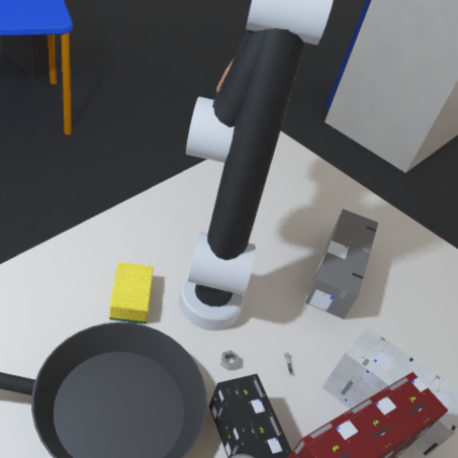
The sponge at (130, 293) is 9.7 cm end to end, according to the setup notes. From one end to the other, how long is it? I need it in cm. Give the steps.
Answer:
Physical size = 9.7 cm (given)
So the length is 9.7 cm.
